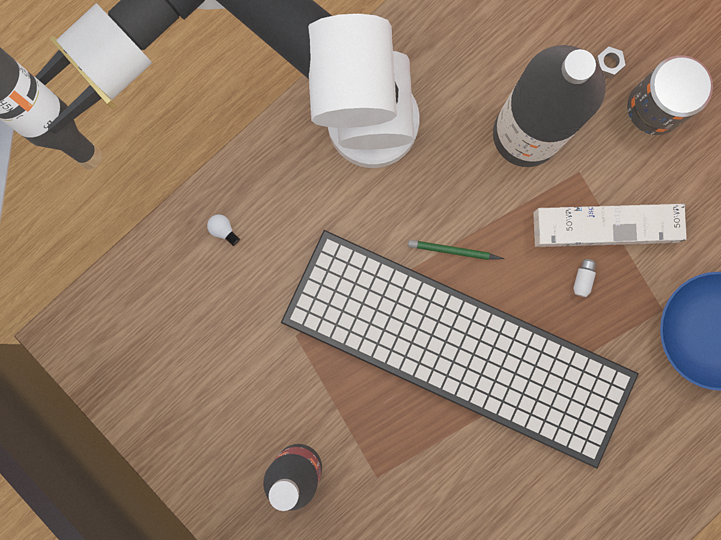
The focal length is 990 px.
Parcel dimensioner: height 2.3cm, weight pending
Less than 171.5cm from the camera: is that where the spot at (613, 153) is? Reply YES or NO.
YES
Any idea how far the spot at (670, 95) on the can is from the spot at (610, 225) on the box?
approx 17.2cm
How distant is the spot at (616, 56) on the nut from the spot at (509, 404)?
My estimate is 46.6cm.
